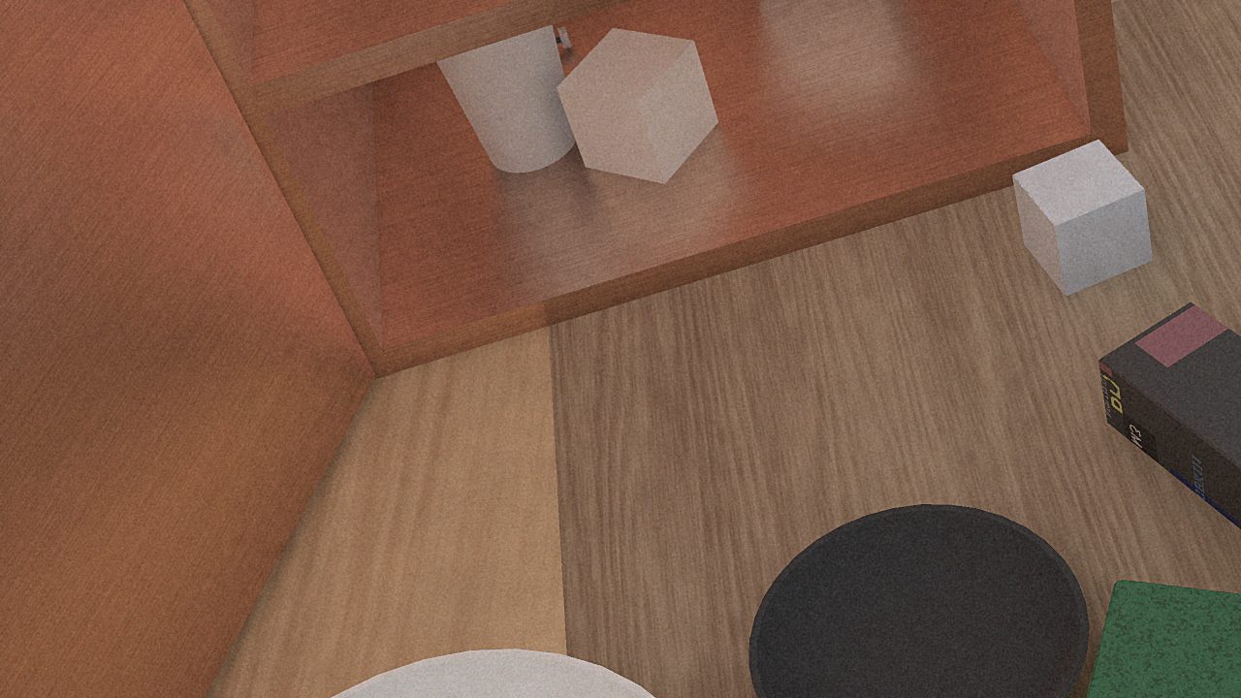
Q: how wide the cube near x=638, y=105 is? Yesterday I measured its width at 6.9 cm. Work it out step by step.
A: Actual size ≈ 6.9 cm (given)
Answer: 6.9 cm
